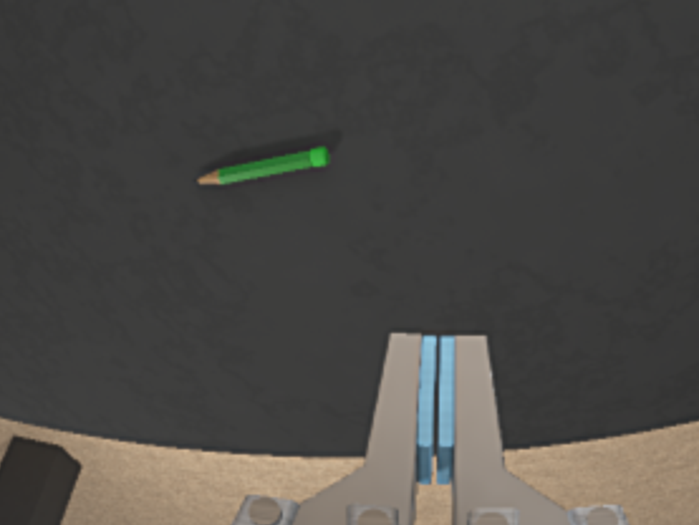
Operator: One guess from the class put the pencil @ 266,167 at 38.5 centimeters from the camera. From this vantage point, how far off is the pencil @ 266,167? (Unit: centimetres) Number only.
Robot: 32.1
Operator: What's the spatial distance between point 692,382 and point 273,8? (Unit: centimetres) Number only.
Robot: 44.7
